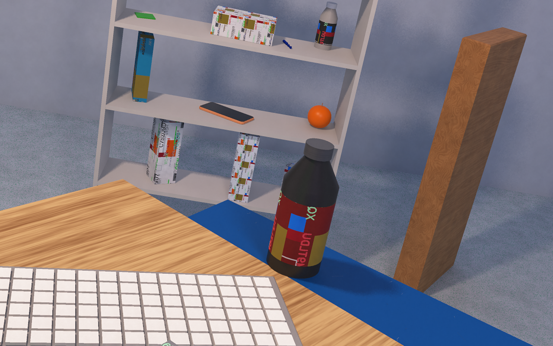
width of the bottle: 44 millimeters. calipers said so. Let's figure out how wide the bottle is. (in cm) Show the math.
True size = 4.4 cm (given)
So the width is 4.4 cm.
